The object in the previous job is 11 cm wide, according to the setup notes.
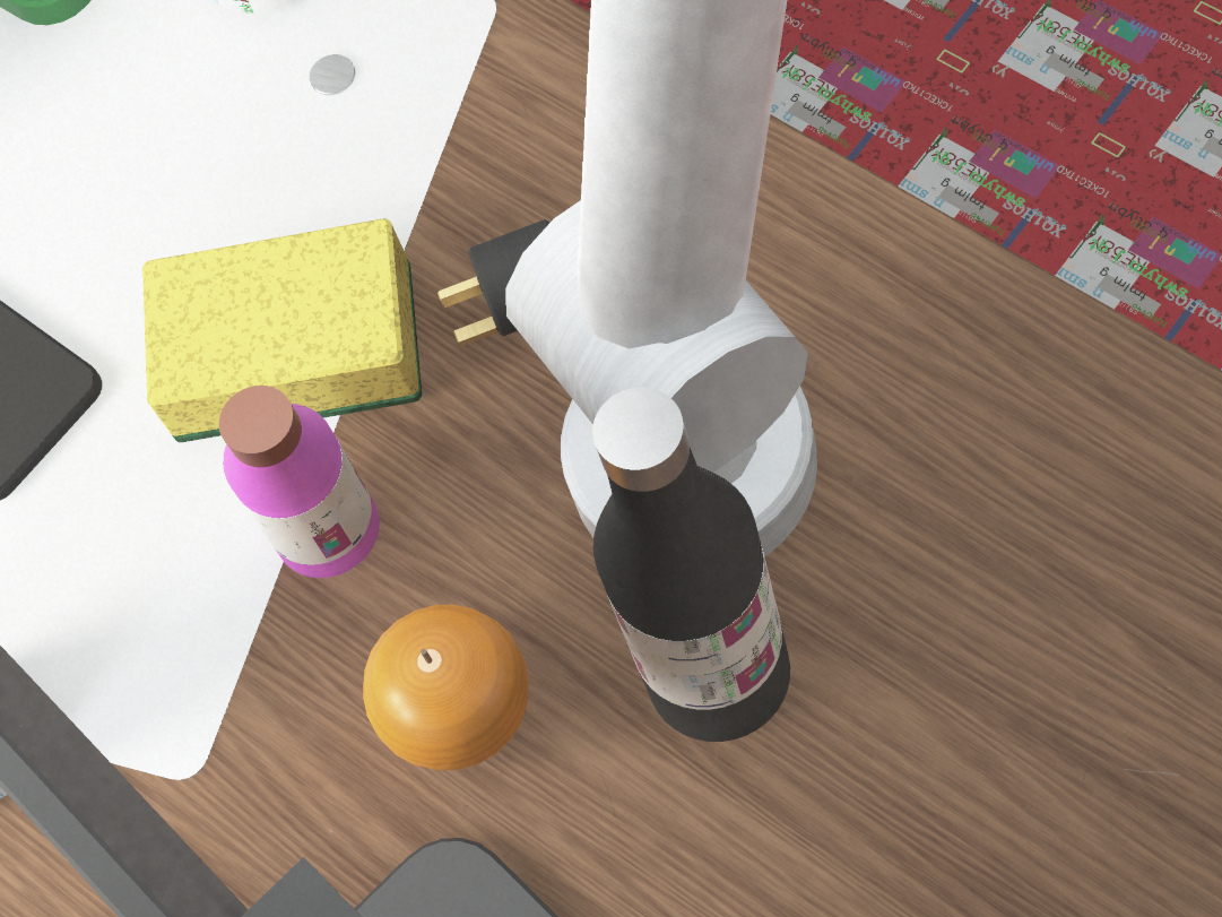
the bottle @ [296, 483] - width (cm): 4.6
